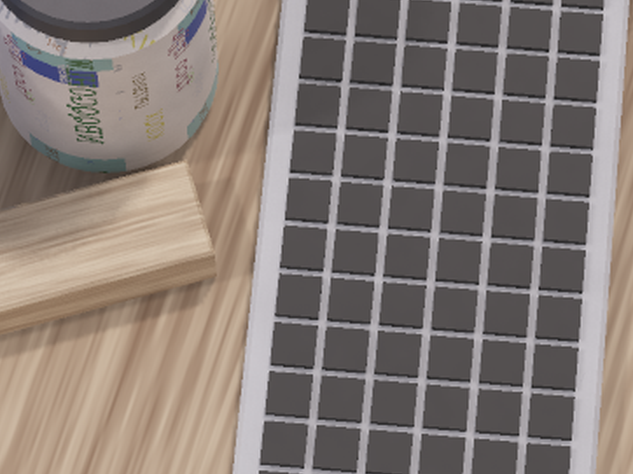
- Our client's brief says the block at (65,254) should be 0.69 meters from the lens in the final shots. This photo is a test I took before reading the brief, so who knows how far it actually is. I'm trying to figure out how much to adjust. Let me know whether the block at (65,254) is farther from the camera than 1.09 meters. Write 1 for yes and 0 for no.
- 1
